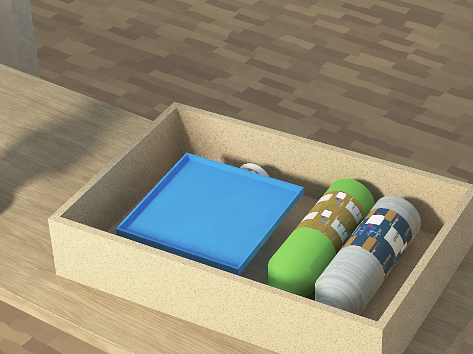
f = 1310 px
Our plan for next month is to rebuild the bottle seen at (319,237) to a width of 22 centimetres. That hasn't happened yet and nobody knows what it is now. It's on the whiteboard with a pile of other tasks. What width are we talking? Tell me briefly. In reality, the bottle seen at (319,237) is 8 centimetres wide.
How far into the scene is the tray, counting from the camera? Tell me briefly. The distance between the lens and the tray is 223 centimetres.
